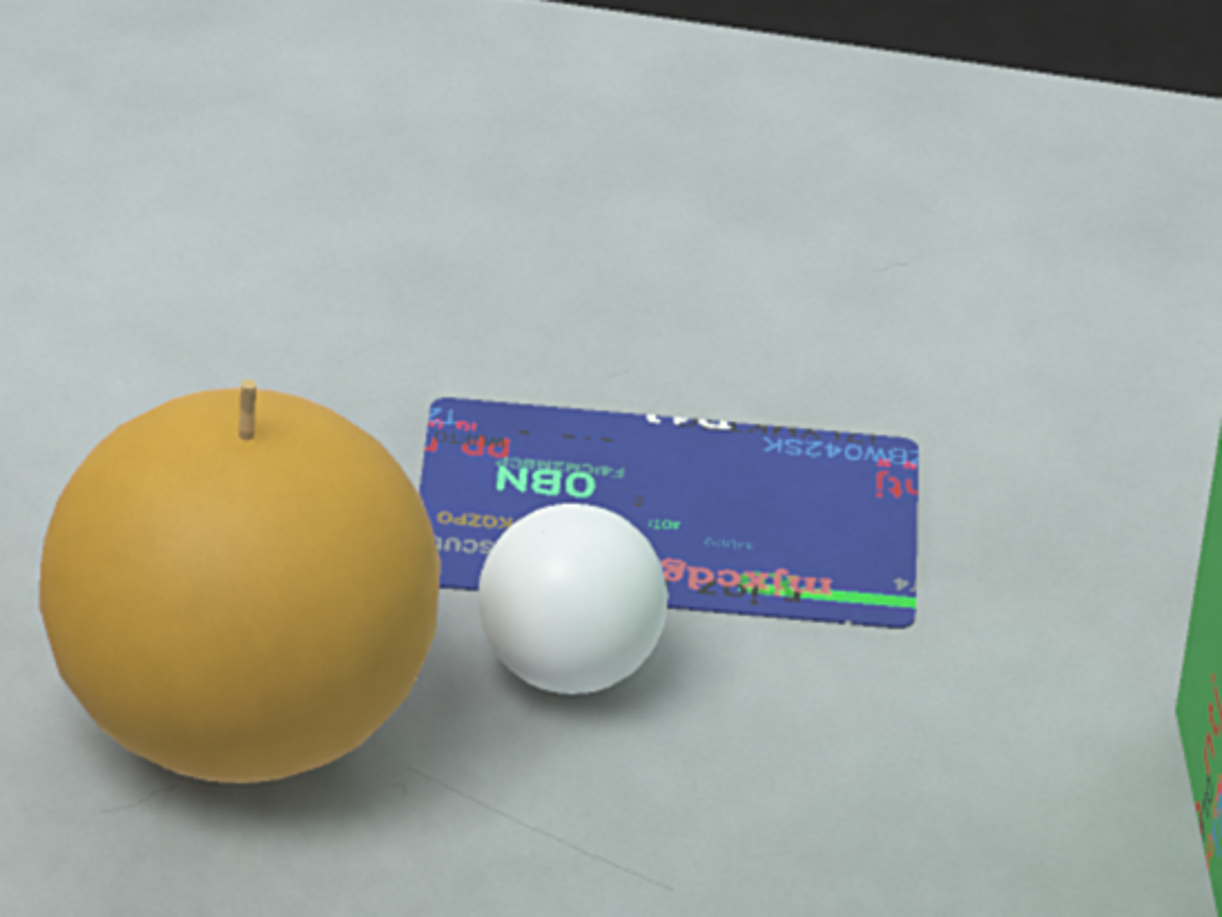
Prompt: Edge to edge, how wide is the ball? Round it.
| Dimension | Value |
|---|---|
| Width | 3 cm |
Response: 3 cm

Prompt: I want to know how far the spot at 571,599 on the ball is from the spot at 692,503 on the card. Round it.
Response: 7 cm

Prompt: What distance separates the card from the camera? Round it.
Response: 104 cm

